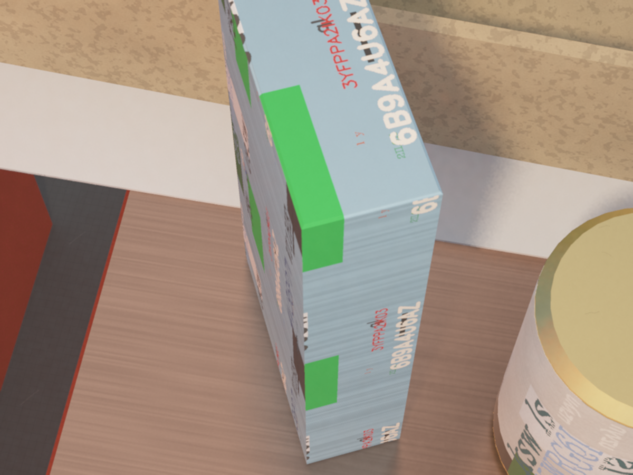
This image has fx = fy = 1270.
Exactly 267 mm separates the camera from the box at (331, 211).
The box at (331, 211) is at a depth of 267 mm.
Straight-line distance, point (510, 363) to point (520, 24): 162 mm.
